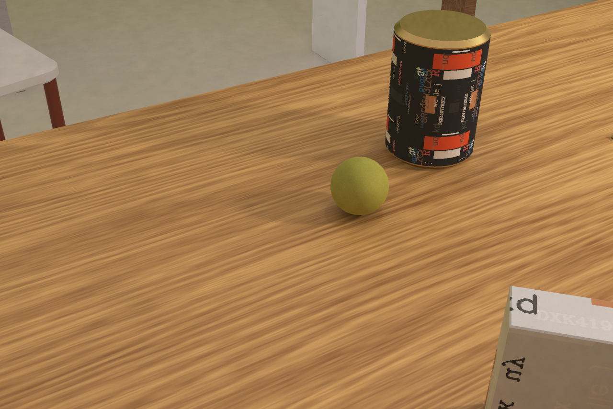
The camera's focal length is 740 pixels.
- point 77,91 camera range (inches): 96.8
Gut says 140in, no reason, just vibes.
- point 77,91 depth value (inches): 96.8
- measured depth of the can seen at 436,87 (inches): 21.9
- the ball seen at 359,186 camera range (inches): 20.4
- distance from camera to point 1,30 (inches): 65.8
